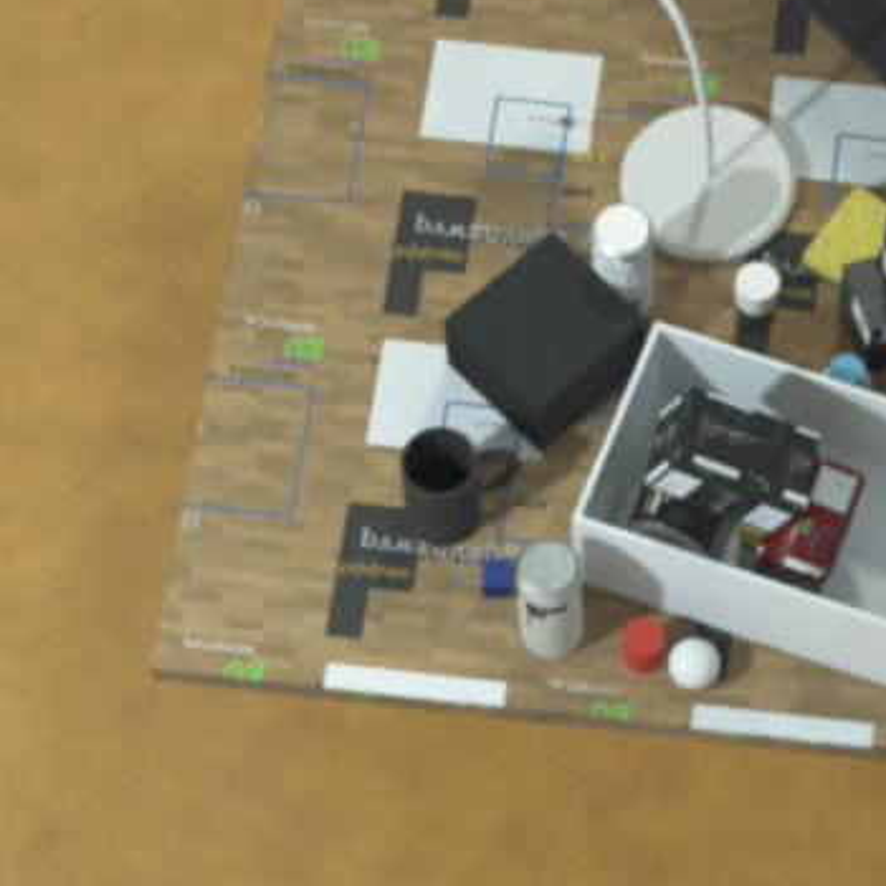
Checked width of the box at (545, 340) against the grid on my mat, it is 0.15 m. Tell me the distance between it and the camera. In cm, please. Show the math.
True size ~ 15.0 cm (given)
Opposite edges: (486, 399), (604, 281)
Size in the image = sqrt((604 - 486)**2 + (399 - 281)**2) = 167 px
Focal length ~ 4340 px
Distance = focal length * true size / size in the image = 4340 * 15.0 / 167 = 389.8 cm
